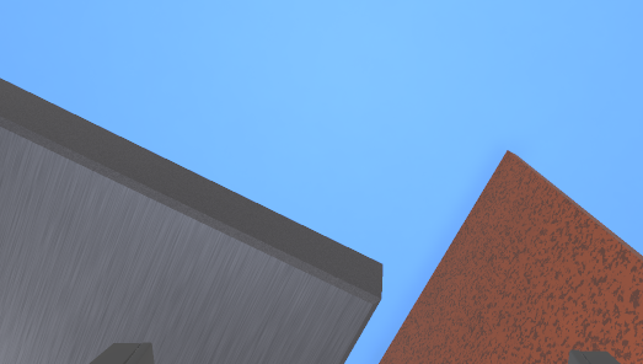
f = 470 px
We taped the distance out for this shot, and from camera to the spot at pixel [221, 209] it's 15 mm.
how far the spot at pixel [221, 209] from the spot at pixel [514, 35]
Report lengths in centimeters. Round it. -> 82 centimeters
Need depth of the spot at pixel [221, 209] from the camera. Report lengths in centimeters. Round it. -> That 15 mm doesn't fit this picture. I'd estimate 15 centimeters.
